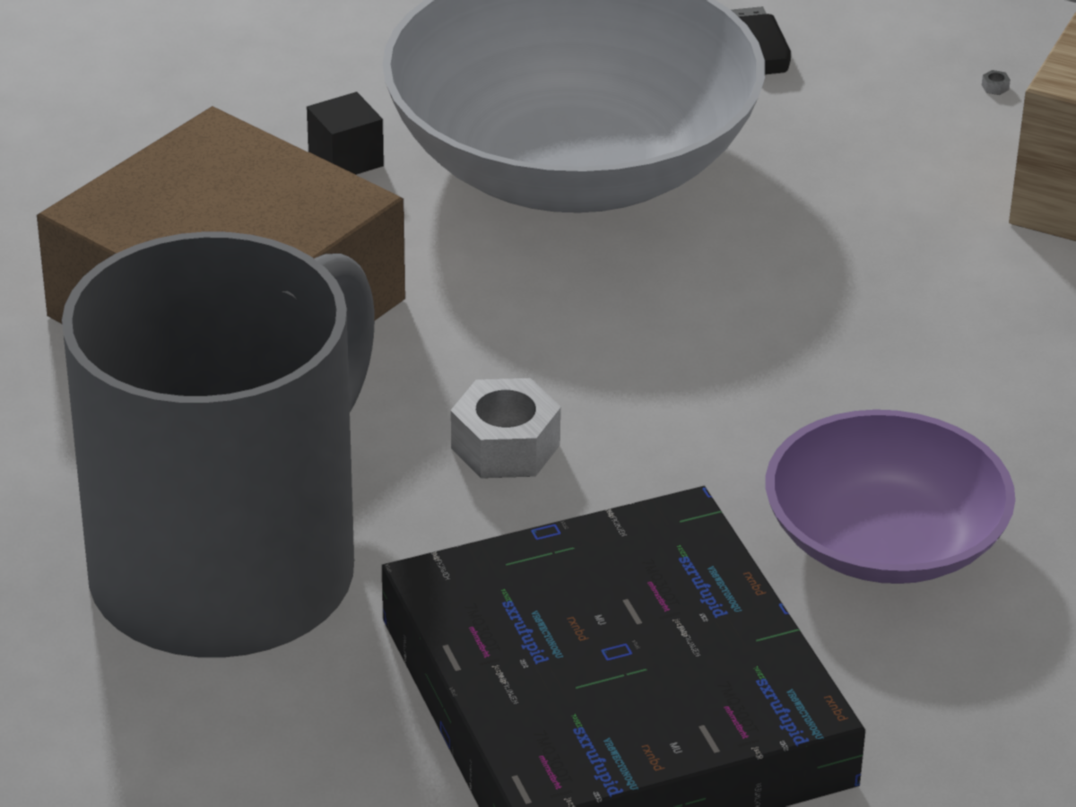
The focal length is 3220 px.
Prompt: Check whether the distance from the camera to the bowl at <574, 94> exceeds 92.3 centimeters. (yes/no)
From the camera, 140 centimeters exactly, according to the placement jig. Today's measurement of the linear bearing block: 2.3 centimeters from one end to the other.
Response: Yes.

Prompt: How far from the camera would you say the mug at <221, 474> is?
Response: The depth is 107.6 centimeters.

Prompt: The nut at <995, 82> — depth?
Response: The depth is 141.1 centimeters.

